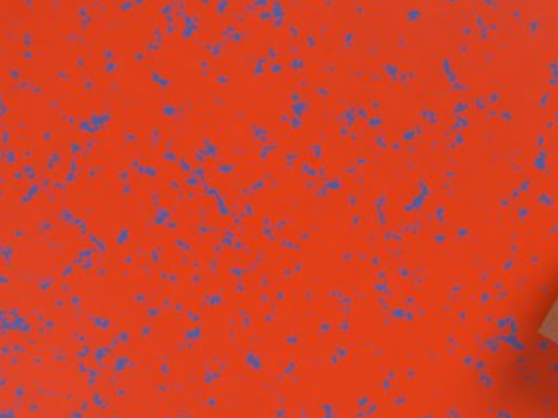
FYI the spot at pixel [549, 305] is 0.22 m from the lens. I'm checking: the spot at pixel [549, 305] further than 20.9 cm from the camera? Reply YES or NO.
YES
